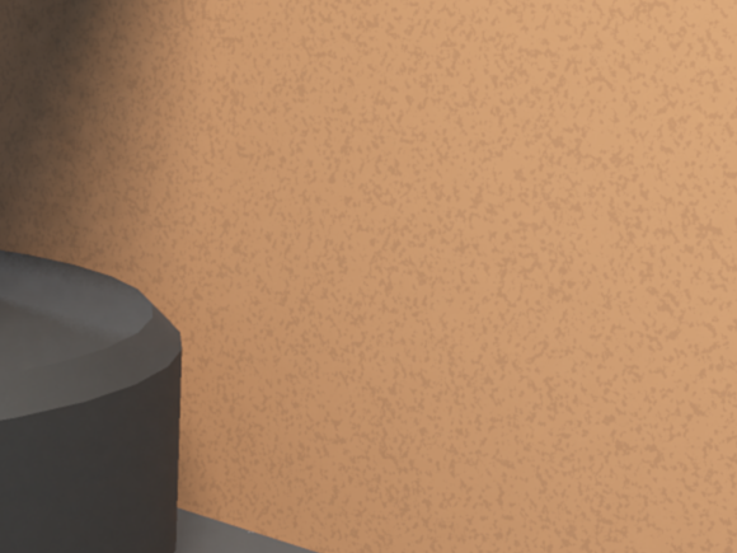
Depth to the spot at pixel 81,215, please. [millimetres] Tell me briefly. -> Approximately 336 millimeters.
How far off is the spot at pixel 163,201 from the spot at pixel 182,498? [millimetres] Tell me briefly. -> Approximately 44 millimeters.
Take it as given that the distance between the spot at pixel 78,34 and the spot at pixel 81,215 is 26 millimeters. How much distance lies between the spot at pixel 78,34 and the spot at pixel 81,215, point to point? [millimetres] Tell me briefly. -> You said it's 26 millimeters.
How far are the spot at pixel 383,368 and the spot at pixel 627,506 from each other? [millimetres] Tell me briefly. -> Straight line: 39 millimeters.
